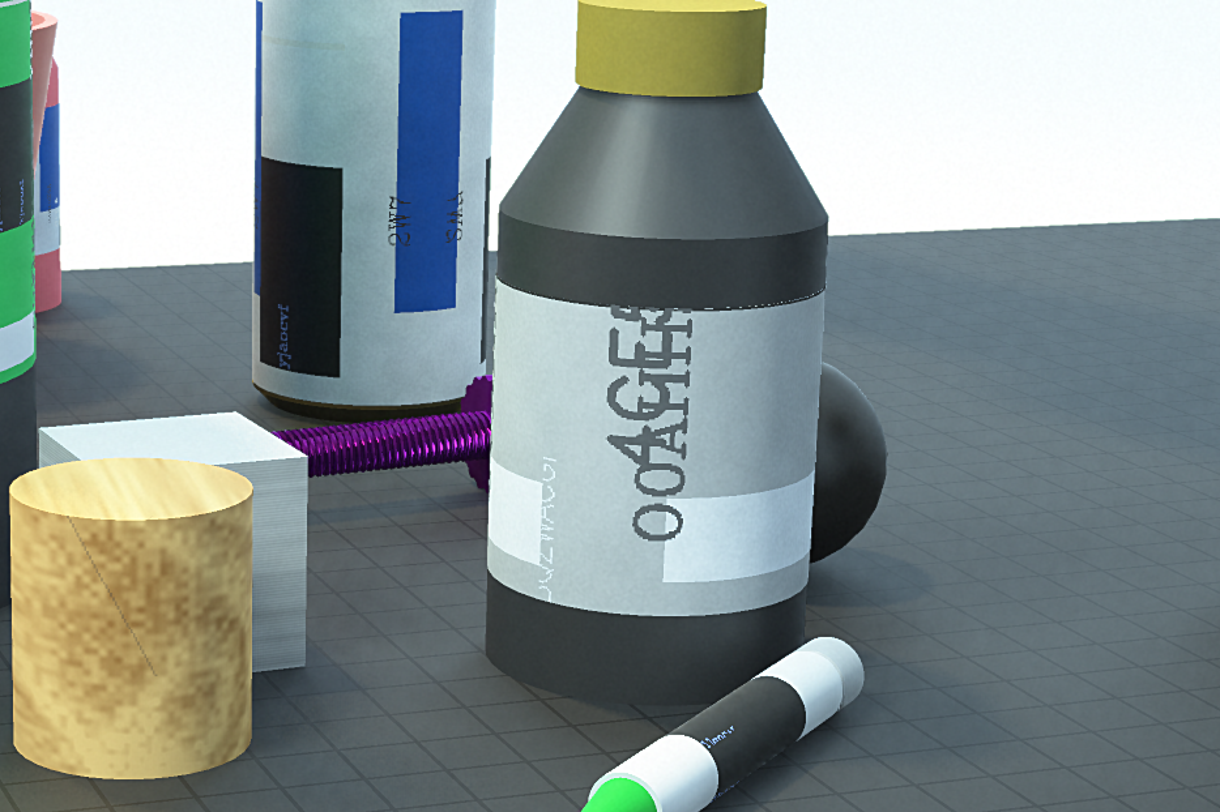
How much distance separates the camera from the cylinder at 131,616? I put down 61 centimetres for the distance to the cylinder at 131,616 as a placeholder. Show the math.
Physical size ≈ 5.1 cm
Edges: (131, 457), (131, 778)
Apparent size = 778 - 457 = 321 px
Focal length ≈ 2930 px
Depth = focal length · physical size / apparent size = 2930 · 5.1 / 321 = 46.6 cm
